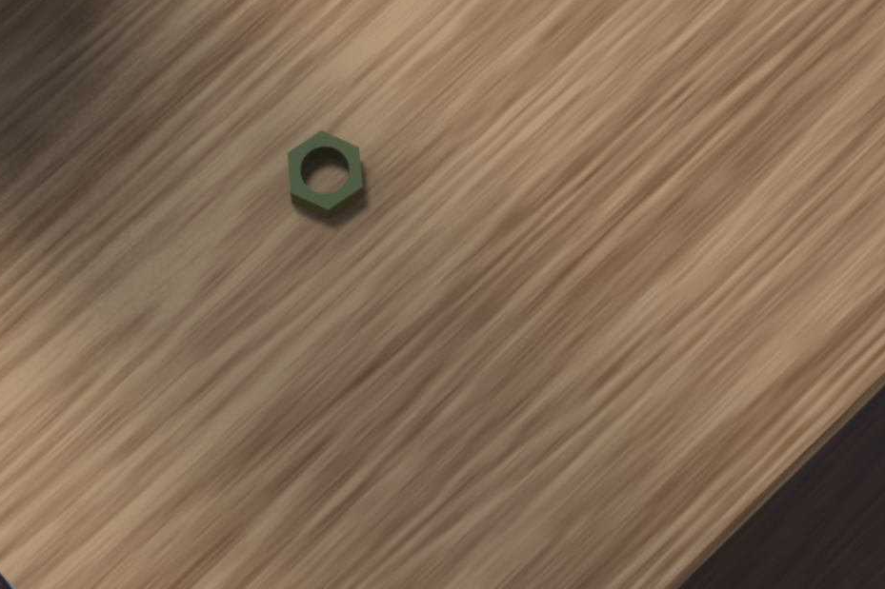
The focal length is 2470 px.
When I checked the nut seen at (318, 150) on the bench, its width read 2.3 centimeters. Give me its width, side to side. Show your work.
True span = 2.3 cm, as given
Answer: 2.3 cm
